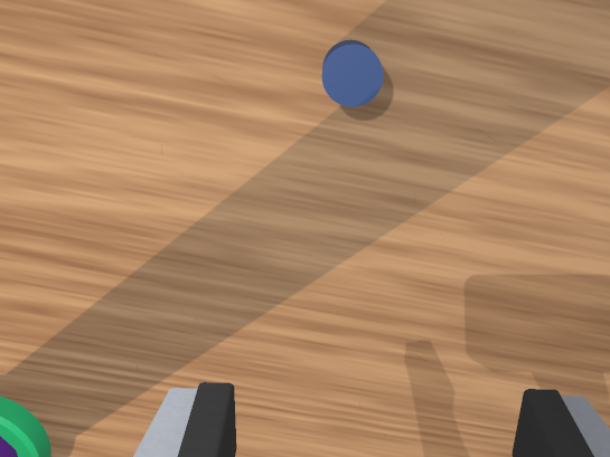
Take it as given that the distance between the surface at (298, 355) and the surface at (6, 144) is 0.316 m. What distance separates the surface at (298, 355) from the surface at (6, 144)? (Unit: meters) Straight line: 0.316 m.
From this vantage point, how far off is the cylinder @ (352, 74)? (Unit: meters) The camera is 0.433 m from the cylinder @ (352, 74).
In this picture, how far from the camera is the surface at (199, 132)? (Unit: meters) Depth: 0.504 m.
